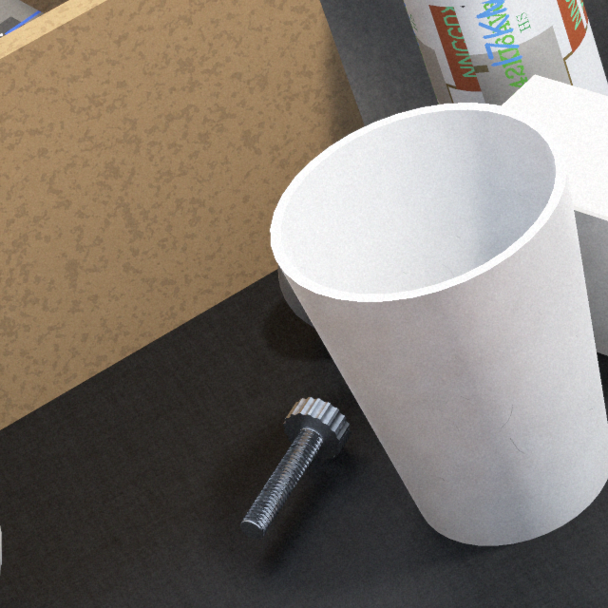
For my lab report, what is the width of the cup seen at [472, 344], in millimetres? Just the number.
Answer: 74
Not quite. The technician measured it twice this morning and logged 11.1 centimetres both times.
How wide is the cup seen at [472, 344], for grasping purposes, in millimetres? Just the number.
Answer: 111
